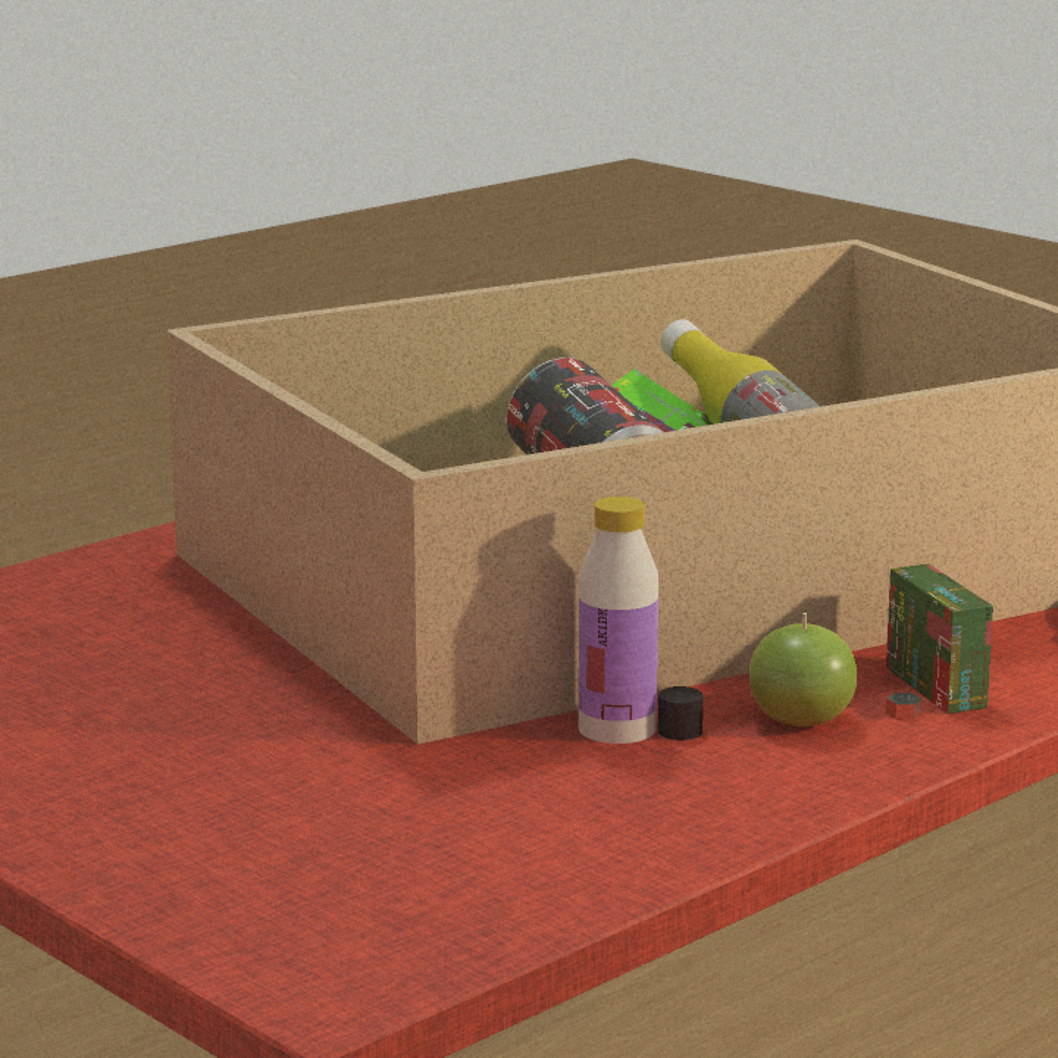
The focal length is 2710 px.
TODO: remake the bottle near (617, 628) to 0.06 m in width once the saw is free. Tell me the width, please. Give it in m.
~0.05 m
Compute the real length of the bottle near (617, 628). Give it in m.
~0.15 m
